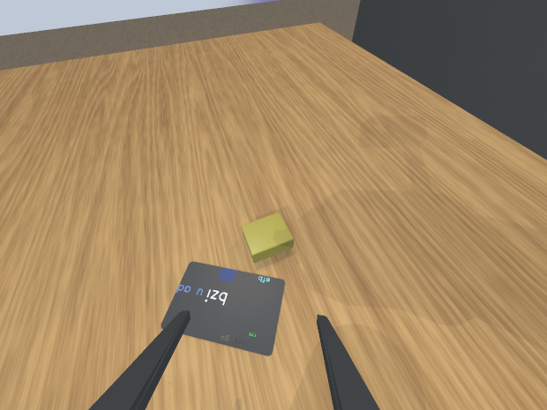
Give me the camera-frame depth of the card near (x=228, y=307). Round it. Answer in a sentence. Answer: The depth at the card near (x=228, y=307) is 0.17m.
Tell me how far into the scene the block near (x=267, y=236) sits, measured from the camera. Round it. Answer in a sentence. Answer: The z-distance from the camera to the block near (x=267, y=236) is 0.19m.
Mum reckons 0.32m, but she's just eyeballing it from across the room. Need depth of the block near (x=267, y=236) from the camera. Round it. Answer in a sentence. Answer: The distance between the lens and the block near (x=267, y=236) is 0.19m.
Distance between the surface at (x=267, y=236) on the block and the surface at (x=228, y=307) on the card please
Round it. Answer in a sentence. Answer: Between the surface at (x=267, y=236) on the block and the surface at (x=228, y=307) on the card, the distance is 0.06m.
